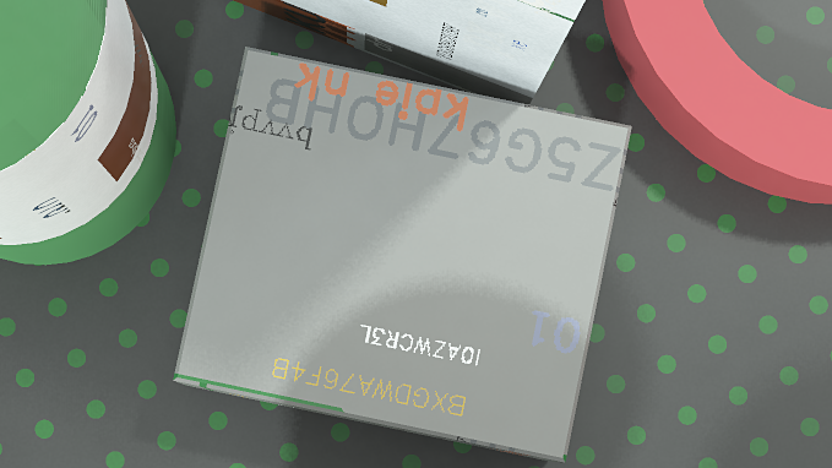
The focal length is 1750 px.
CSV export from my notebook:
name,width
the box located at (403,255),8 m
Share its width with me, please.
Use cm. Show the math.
8 m can't be right, so I'll go by the picture.
Depth ≈ 36.2 cm
Edge pixels: (208, 214), (597, 295)
Size in the image = sqrt((597 - 208)^2 + (295 - 214)^2) = 397 px
Actual size = depth * size in the image / focal length = 36.2 * 397 / 1750 = 8.2 cm
